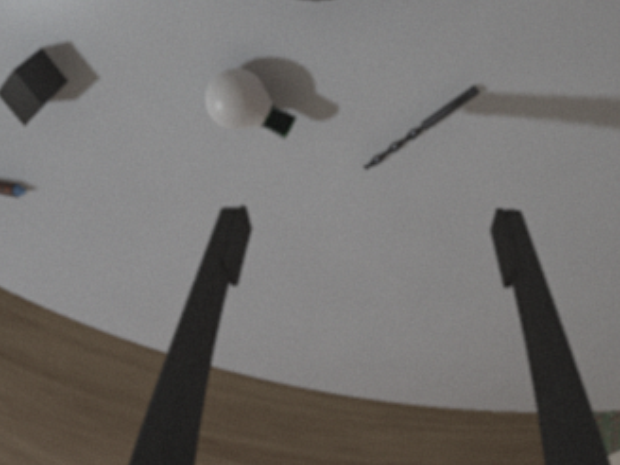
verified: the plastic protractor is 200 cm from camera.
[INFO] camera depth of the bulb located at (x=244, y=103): 16.9 cm
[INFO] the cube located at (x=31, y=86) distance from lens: 17.9 cm
